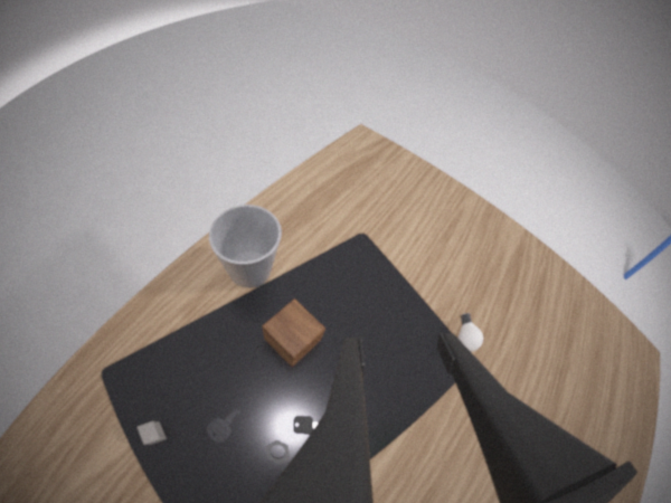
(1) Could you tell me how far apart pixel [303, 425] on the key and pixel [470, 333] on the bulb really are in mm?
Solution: roughly 255 mm
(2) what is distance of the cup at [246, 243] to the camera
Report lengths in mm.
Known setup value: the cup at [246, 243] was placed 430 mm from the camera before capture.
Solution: 430 mm
